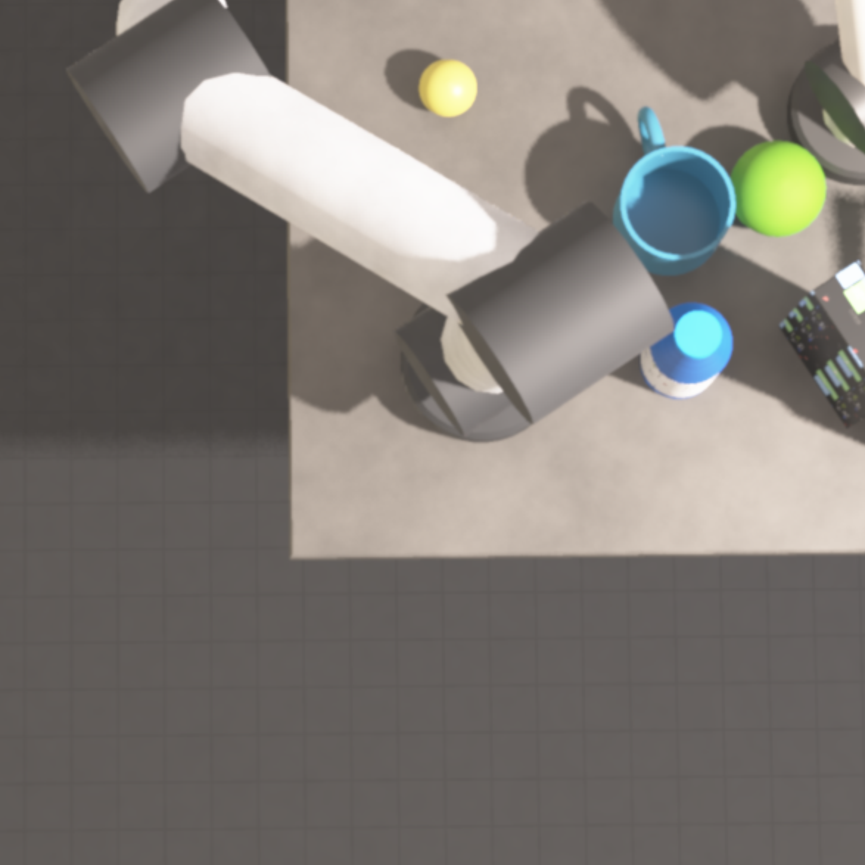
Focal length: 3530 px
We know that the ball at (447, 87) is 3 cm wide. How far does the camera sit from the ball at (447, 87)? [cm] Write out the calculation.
True size = 3.0 cm (given)
Edge pixels: (420, 87), (475, 87)
Size in pixels = 475 - 420 = 55 px
Depth = focal length * true size / size in pixels = 3530 * 3.0 / 55 = 192.5 cm
